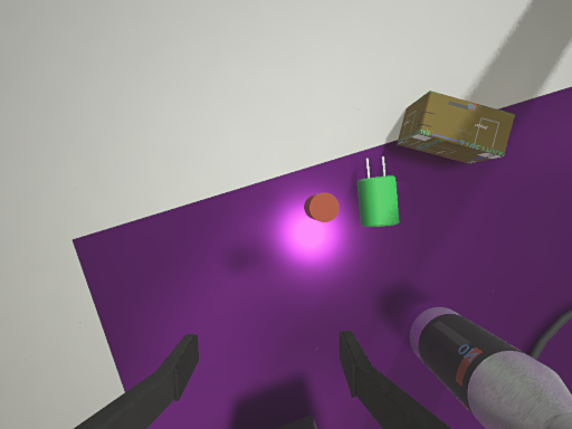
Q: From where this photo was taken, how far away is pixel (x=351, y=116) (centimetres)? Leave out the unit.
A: 23.6
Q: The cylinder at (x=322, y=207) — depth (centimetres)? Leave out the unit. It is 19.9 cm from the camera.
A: 19.9
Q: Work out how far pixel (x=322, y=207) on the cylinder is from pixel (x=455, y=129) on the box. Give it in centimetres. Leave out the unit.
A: 11.1
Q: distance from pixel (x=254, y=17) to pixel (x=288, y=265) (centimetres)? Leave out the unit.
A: 20.7
